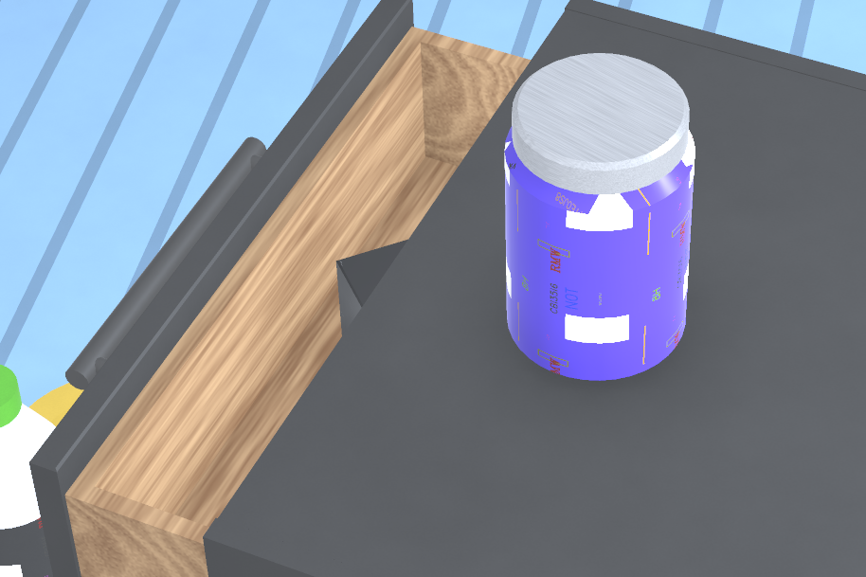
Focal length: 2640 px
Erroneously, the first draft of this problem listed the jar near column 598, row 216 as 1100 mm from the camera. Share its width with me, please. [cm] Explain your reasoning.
Distance: about 93.9 cm
Endpoints: (505, 216), (691, 216)
Size in pixels = 691 - 505 = 186 px
Actual size = distance * size in pixels / focal length = 93.9 * 186 / 2640 = 6.6 cm
